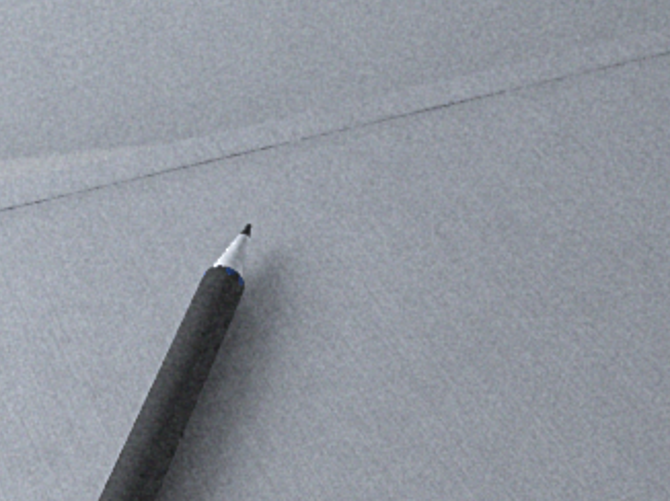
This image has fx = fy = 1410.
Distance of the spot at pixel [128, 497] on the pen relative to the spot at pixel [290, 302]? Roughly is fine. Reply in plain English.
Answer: In the real scene, the spot at pixel [128, 497] on the pen and the spot at pixel [290, 302] are separated by 3 inches, point to point.
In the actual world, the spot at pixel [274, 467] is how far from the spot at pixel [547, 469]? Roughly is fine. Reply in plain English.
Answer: From the spot at pixel [274, 467] to the spot at pixel [547, 469] it is 2 inches.
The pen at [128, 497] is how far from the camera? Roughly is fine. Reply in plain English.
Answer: Along the camera's viewing axis, the pen at [128, 497] is 10 inches out.
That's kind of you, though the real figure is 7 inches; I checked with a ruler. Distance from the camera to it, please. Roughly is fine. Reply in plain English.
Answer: Measured from the camera, the pen at [128, 497] is 7 inches away.
